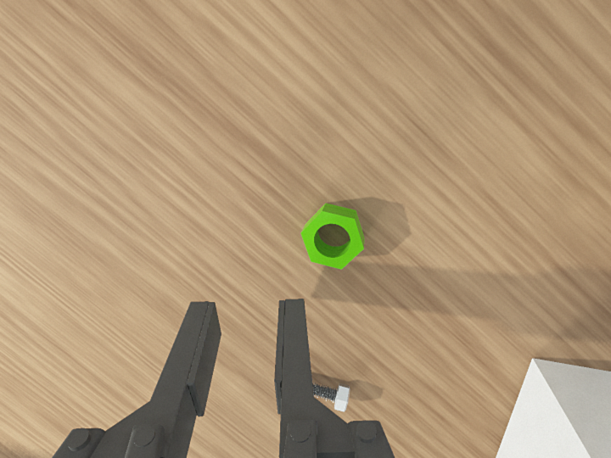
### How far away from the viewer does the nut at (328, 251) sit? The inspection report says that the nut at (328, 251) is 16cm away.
16cm

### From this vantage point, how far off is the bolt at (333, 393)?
Approx. 18cm

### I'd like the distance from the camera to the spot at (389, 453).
Approx. 10cm

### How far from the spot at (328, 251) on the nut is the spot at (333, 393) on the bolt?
Approx. 8cm

